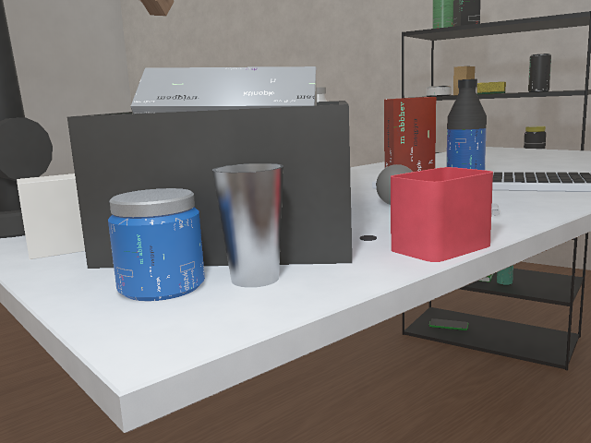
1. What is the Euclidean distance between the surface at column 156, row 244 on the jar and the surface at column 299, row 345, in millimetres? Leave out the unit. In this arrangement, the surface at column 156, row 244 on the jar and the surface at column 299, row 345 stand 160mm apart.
160
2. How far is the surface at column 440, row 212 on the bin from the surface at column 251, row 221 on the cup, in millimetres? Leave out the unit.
205
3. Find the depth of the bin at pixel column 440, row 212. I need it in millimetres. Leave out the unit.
580
